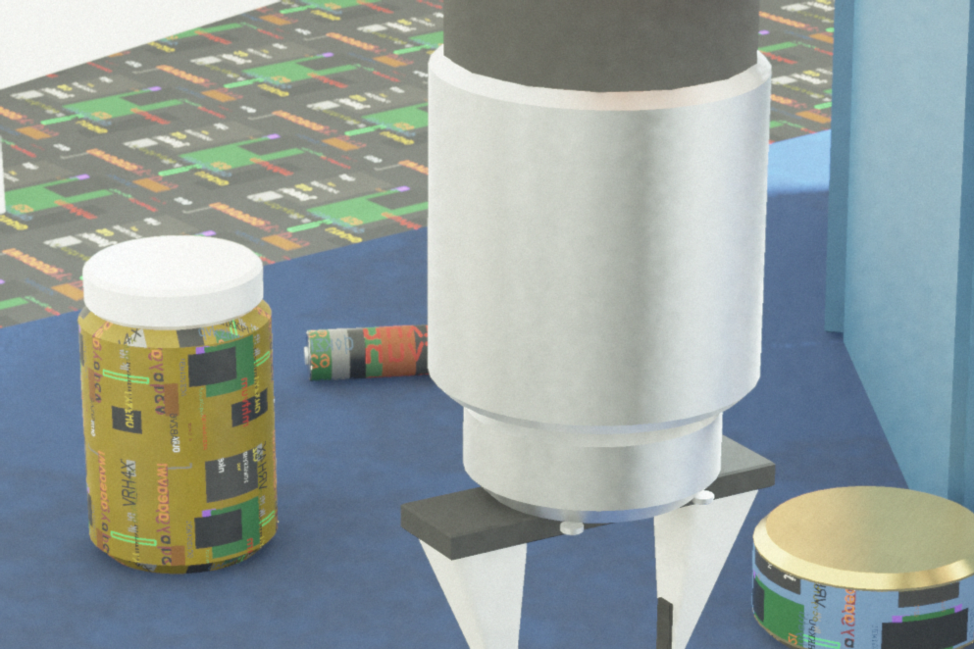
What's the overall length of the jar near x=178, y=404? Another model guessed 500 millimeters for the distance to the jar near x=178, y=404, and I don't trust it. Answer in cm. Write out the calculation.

Depth ≈ 122.7 cm
Edges: (172, 236), (182, 572)
Size in pixels = sqrt((182 - 172)^2 + (572 - 236)^2) = 336 px
Focal length ≈ 3400 px
Physical size = depth * size in pixels / focal length = 122.7 * 336 / 3400 = 12.1 cm
